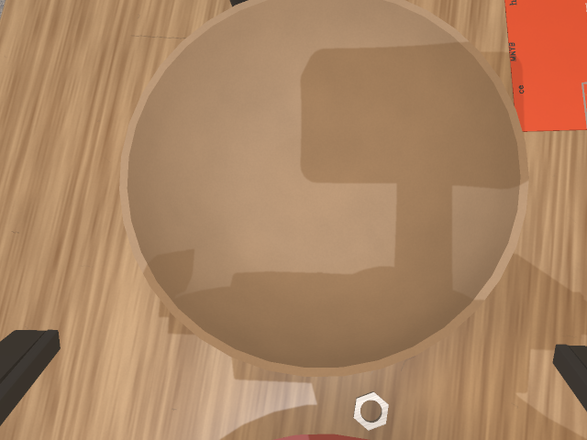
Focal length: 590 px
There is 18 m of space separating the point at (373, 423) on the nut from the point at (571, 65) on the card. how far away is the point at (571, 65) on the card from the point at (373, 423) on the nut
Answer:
It looks closer to 18 cm, so I'd double-check that 18 m.
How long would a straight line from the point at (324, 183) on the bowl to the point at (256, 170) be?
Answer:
~3.1 cm
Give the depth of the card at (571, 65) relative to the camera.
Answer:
~26.6 cm
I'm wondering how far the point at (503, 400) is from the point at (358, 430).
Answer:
~6 cm
